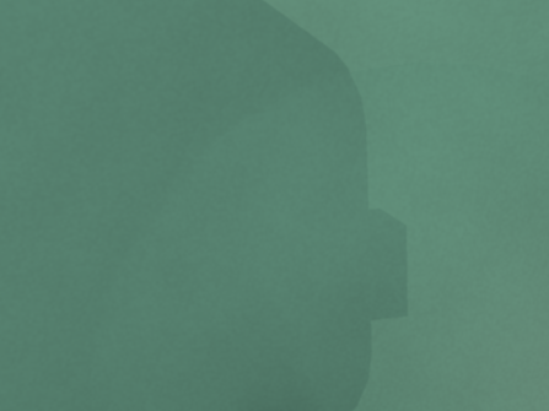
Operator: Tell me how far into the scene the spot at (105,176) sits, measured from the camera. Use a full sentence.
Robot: The spot at (105,176) has a depth from the camera of 10.4 cm.
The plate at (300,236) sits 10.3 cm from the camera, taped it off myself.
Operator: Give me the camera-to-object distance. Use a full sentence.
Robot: The plate at (300,236) sits 10.3 cm from the camera.
